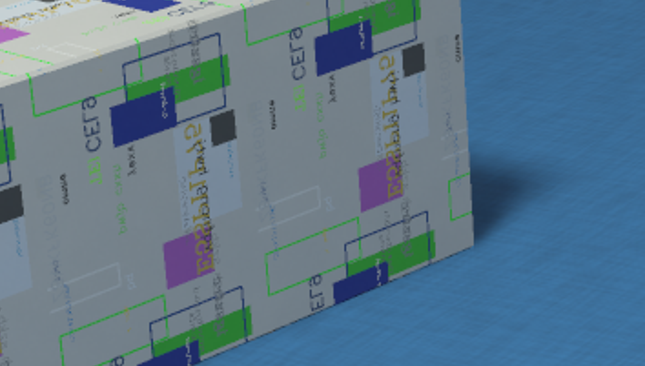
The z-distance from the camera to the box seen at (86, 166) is 0.474 m.
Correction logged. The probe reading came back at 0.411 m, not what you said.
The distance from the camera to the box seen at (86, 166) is 0.411 m.
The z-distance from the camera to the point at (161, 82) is 0.418 m.
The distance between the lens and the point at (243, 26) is 0.428 m.
